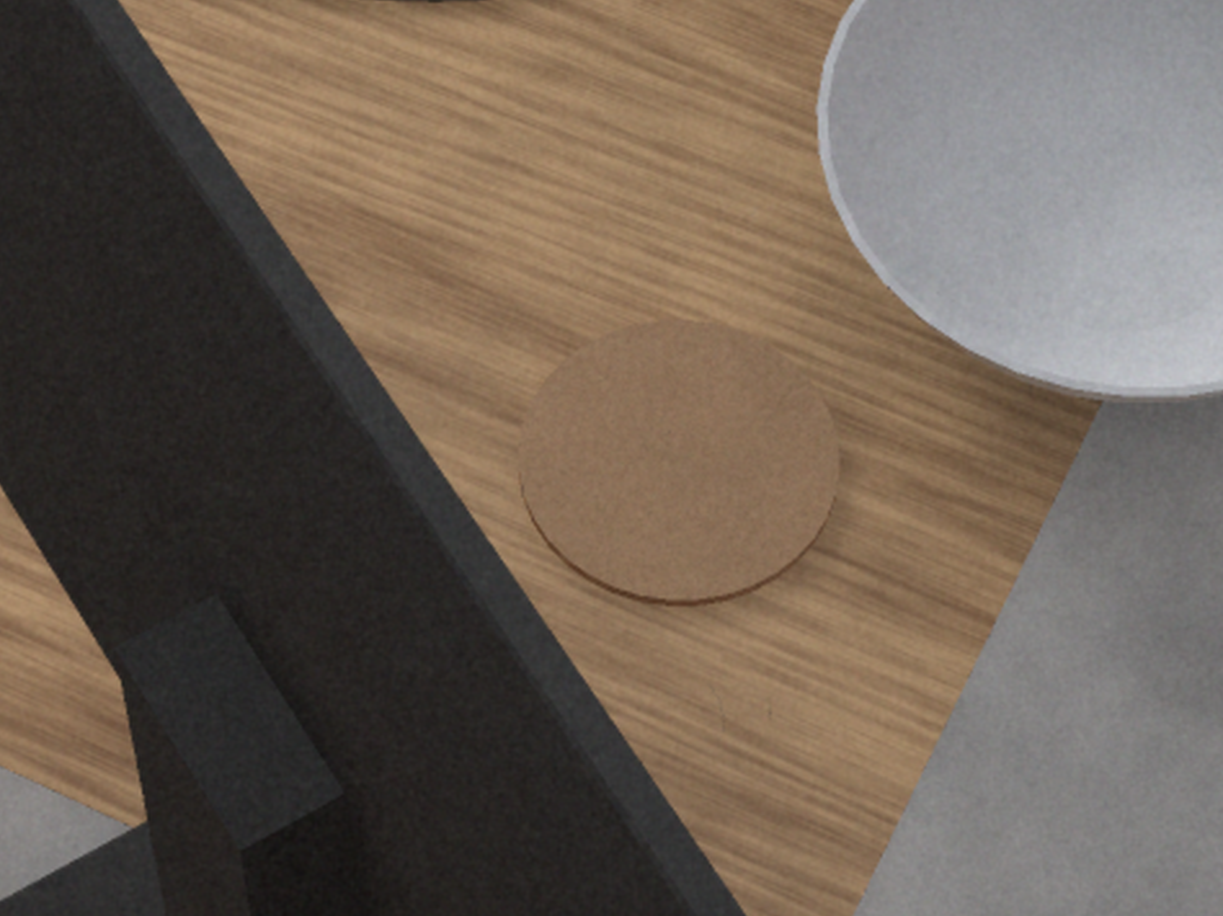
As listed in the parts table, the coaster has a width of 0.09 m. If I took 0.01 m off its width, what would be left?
0.08 m
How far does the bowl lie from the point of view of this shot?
1.29 m
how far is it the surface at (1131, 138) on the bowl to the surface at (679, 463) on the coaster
0.17 m
